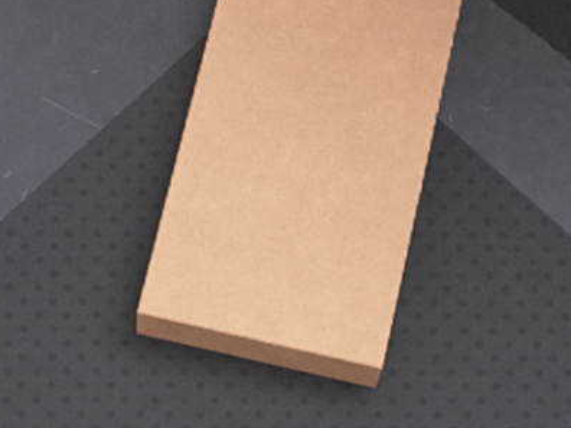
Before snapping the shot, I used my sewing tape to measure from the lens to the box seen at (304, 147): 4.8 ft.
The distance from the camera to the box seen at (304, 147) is 4.8 ft.
